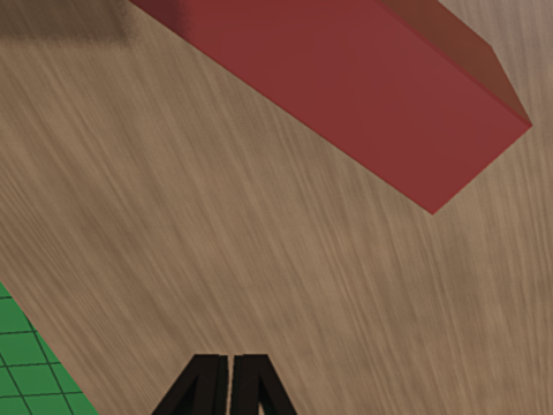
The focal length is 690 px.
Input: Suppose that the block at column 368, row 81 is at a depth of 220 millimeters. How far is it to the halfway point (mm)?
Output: 110 millimeters
